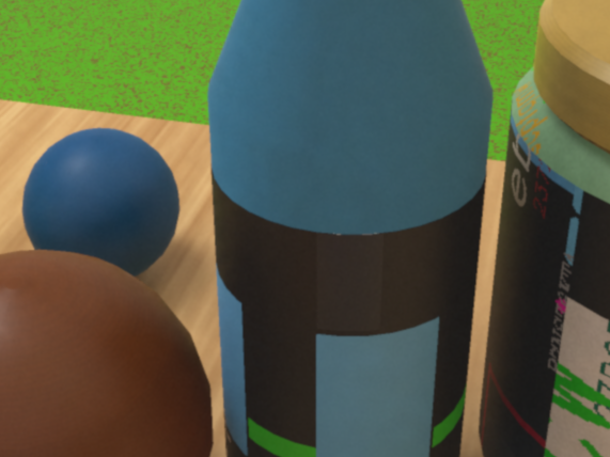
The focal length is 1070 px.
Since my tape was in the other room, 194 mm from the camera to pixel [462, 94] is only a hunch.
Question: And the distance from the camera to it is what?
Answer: roughly 167 mm

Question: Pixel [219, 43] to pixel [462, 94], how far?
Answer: roughly 2027 mm

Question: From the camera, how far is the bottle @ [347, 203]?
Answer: roughly 166 mm

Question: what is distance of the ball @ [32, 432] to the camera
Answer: roughly 173 mm

